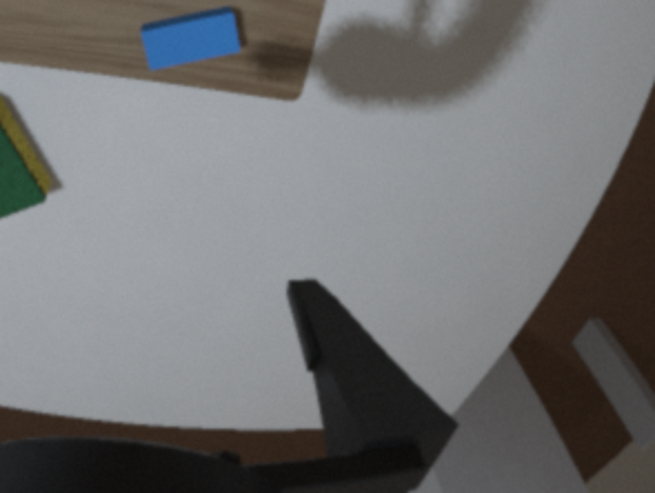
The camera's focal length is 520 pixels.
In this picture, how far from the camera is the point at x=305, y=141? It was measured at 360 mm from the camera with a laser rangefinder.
The camera is 360 mm from the point at x=305, y=141.

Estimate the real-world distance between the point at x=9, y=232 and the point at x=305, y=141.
233 mm

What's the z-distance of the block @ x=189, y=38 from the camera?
That's 272 mm.

